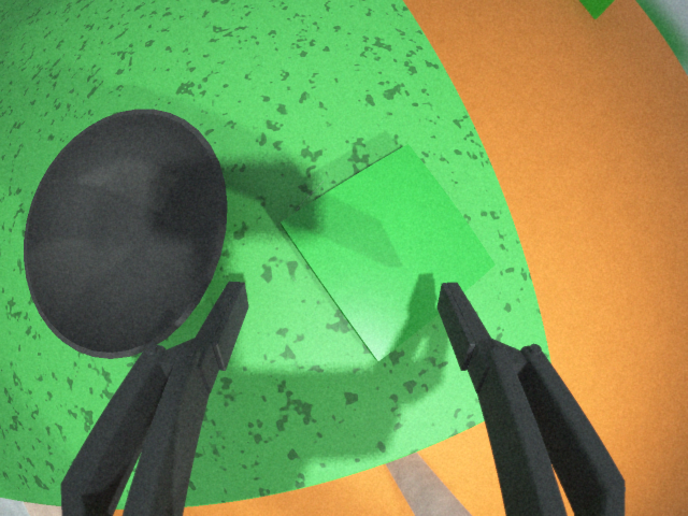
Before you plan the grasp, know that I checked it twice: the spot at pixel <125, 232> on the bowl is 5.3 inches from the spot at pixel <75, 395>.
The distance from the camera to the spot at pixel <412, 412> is 8.1 inches.
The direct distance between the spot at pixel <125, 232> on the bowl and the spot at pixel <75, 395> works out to 5.3 inches.
